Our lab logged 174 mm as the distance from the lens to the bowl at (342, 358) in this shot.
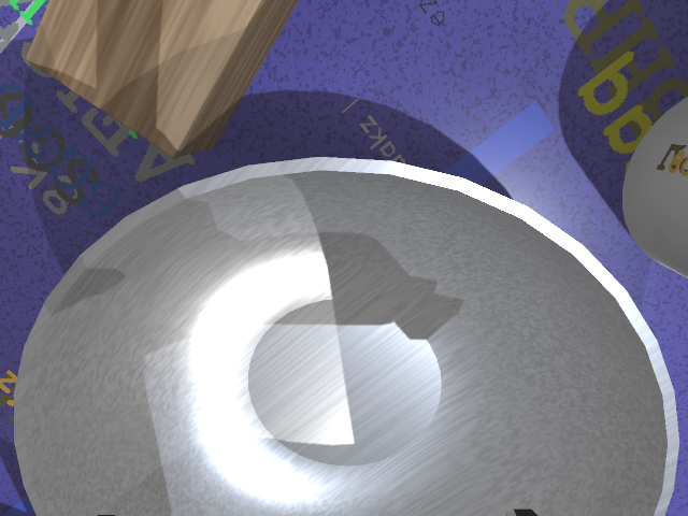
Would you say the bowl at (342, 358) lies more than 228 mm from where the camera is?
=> nope
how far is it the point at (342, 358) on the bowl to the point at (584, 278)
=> about 92 mm
